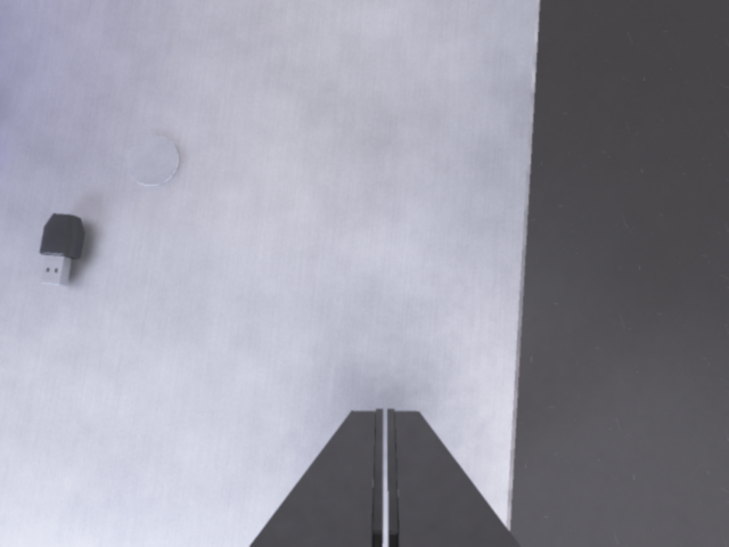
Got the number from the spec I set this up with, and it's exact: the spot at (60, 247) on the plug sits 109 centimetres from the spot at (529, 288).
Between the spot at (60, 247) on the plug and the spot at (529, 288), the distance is 109 centimetres.
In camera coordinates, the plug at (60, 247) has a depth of 24 centimetres.
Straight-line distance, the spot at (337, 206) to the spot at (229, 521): 15 centimetres.
